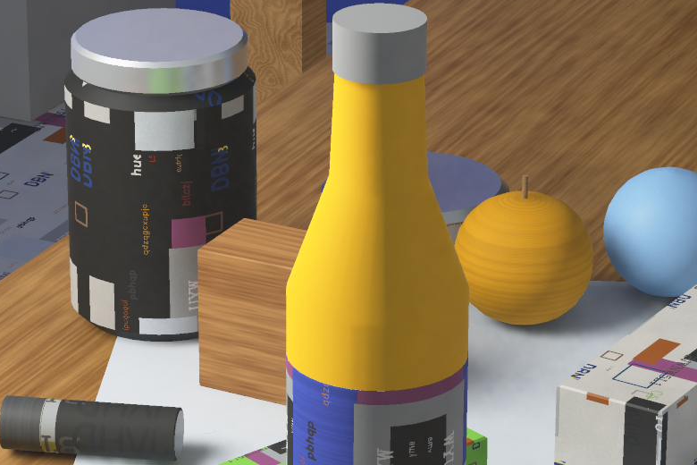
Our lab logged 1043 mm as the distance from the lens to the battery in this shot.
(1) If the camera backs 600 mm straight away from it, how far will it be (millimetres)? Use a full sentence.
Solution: That would be 1643 mm.
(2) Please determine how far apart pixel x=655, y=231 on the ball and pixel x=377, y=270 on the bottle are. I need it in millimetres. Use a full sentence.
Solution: Taking depth into account, pixel x=655, y=231 on the ball and pixel x=377, y=270 on the bottle are 317 mm apart.
